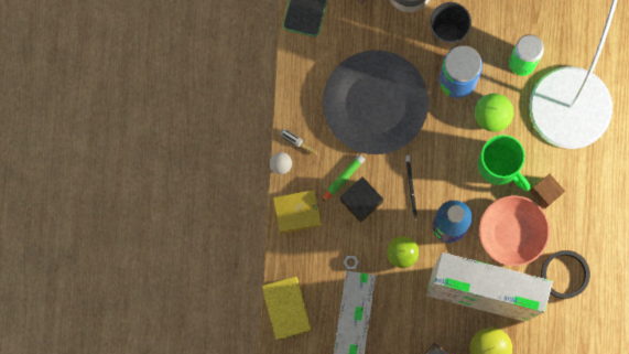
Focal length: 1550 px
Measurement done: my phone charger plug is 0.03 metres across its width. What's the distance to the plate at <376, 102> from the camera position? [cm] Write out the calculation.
Real size ~ 20.3 cm
Opposite edges: (323, 102), (427, 102)
Apparent size = 427 - 323 = 104 px
Depth = focal length * real size / apparent size = 1550 * 20.3 / 104 = 302.5 cm
